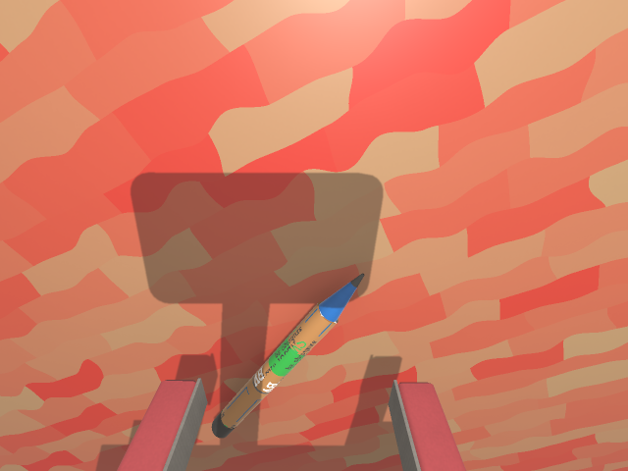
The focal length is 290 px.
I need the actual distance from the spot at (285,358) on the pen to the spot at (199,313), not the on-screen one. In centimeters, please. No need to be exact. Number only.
4
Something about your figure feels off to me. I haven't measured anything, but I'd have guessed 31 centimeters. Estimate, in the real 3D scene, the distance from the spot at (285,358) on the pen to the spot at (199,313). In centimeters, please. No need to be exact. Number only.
4
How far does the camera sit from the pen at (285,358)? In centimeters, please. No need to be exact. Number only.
12
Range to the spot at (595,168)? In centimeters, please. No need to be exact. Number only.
9
